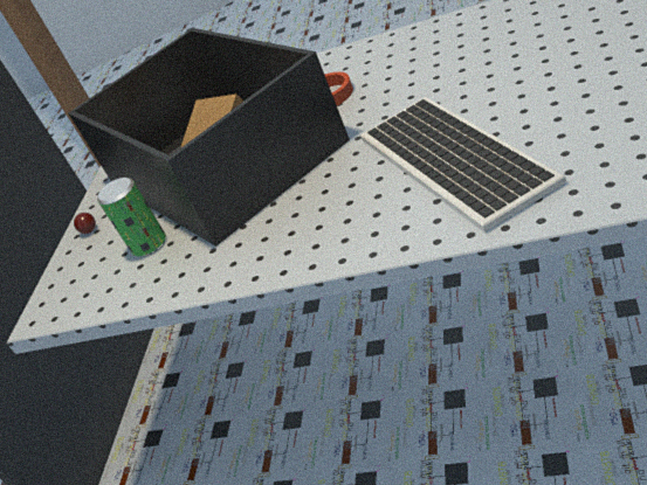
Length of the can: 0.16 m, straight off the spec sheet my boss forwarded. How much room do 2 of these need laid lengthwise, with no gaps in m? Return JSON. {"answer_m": 0.32}
